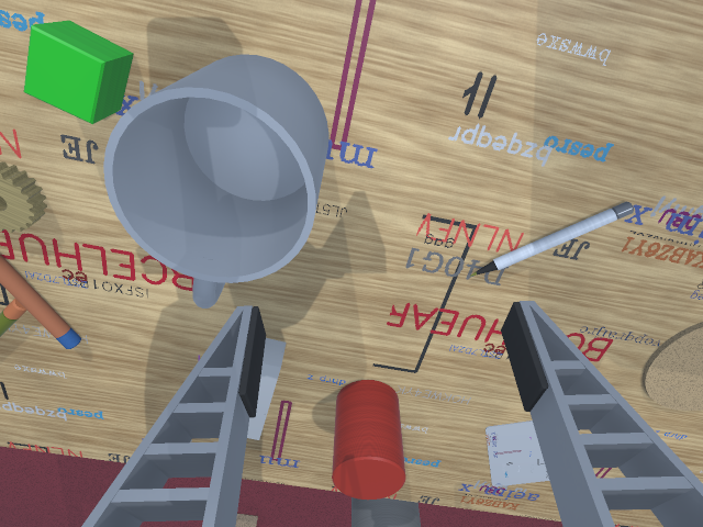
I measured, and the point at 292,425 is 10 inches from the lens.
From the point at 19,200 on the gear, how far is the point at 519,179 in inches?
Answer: 7.7
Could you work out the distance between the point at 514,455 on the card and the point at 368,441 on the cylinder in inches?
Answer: 4.6
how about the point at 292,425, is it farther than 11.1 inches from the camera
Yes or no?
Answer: No
